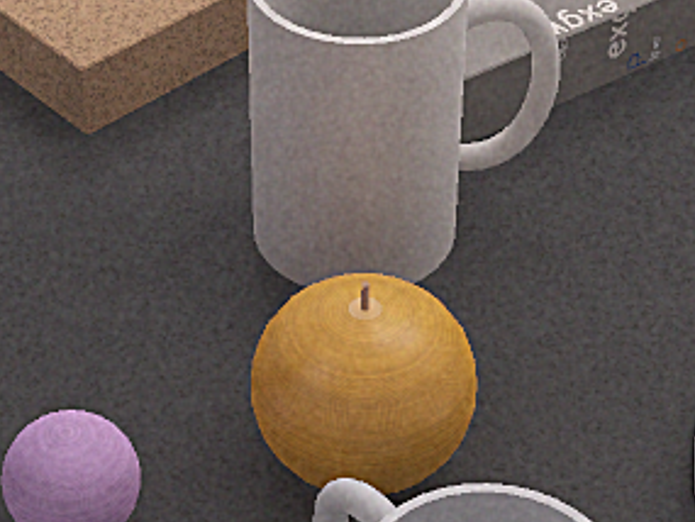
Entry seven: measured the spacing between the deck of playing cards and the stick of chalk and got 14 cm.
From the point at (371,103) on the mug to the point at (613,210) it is 13 cm.
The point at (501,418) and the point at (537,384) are 2 cm apart.
